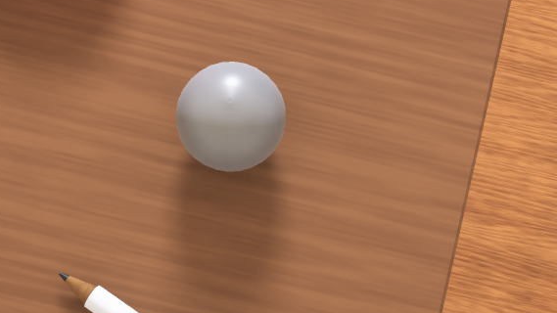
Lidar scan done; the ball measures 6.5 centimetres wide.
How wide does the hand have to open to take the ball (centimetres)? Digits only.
6.5

